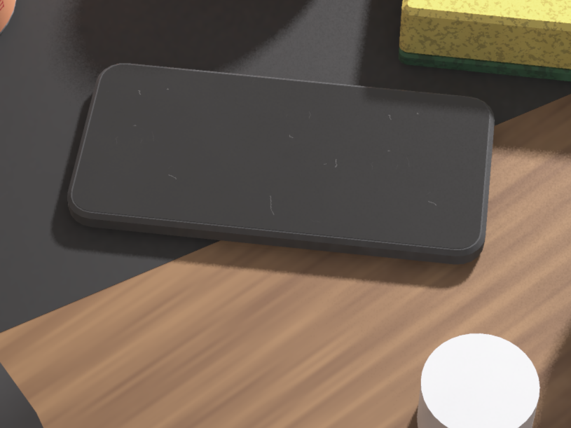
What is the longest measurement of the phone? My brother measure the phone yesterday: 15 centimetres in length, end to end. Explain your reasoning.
Physical size ~ 15.0 cm (from the question)
There's nothing to calculate: the length is 15.0 cm.
